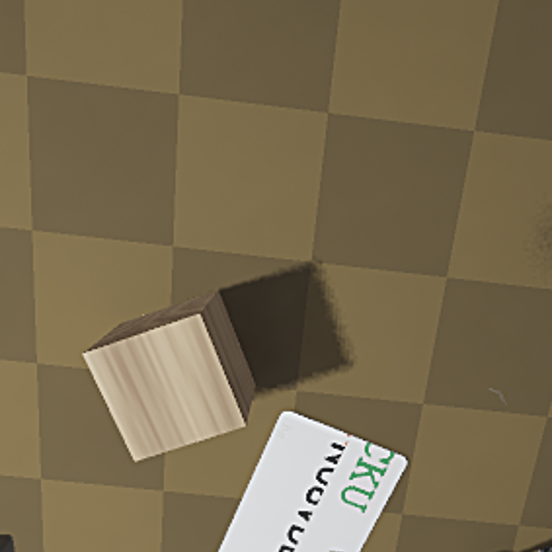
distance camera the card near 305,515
0.228 metres
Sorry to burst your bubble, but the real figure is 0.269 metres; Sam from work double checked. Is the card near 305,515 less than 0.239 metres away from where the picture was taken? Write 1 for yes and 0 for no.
0
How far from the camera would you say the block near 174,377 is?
0.214 metres
